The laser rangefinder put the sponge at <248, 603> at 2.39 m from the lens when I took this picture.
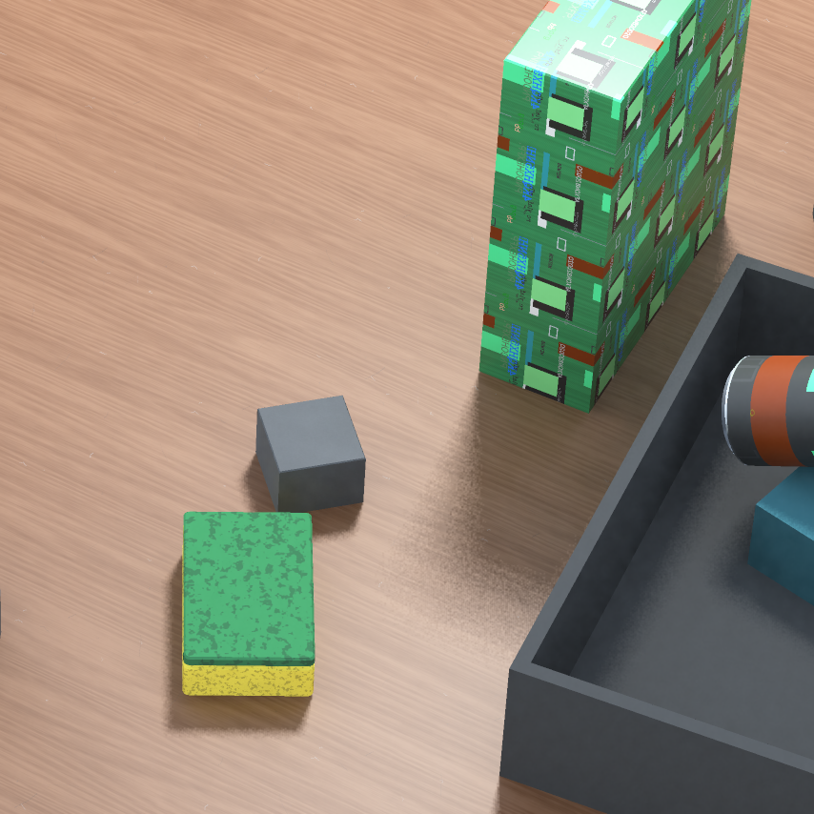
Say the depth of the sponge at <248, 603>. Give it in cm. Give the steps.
Depth = 239.0 cm (as stated)
No estimate is needed, so the answer is 239.0 cm.
